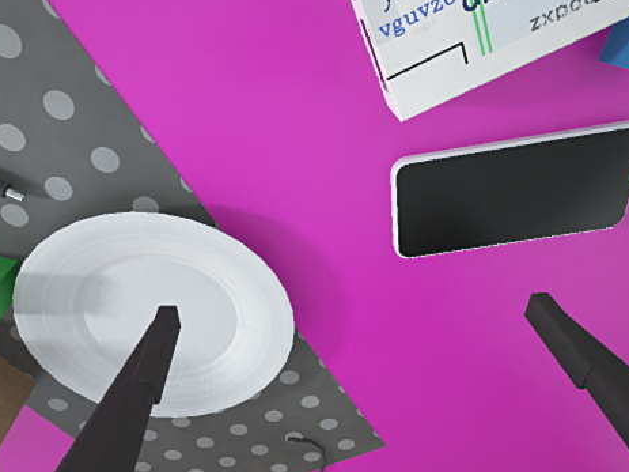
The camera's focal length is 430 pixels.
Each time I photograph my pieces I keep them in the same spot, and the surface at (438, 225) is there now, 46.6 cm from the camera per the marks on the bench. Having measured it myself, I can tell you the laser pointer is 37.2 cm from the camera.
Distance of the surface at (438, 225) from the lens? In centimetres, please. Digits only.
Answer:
46.6
